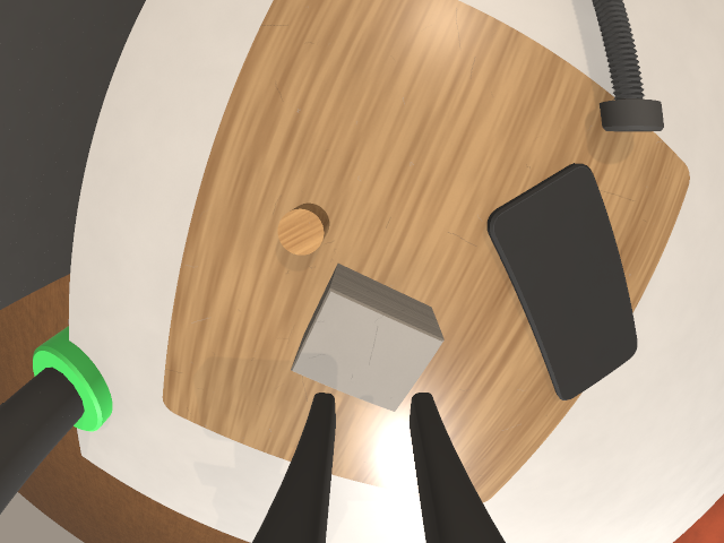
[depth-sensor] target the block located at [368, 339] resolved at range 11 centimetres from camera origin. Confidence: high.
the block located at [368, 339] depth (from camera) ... 11 centimetres.
